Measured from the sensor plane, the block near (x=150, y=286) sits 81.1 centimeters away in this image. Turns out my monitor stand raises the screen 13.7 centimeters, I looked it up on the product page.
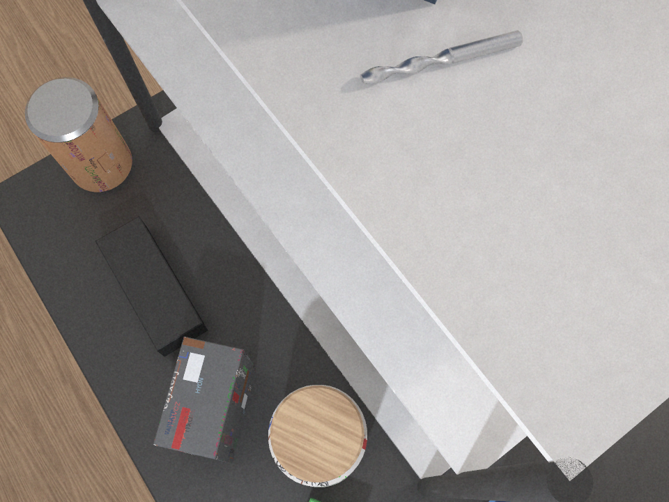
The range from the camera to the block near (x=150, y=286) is 81.1 centimeters.
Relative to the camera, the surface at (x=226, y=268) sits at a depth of 85.8 centimeters.
